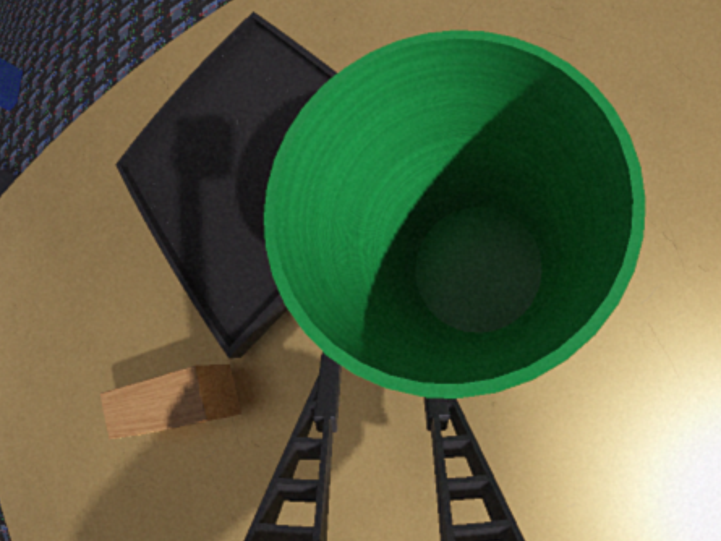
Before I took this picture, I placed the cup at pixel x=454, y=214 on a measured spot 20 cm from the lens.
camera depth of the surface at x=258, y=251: 23.3 cm
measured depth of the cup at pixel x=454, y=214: 20 cm
